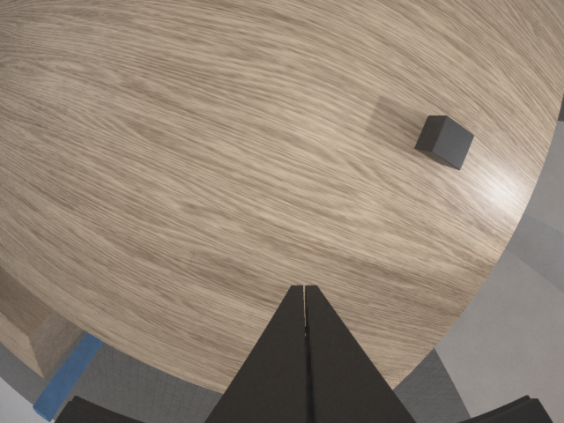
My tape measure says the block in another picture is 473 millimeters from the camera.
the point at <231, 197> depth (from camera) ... 219 millimeters
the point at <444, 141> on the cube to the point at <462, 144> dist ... 18 millimeters
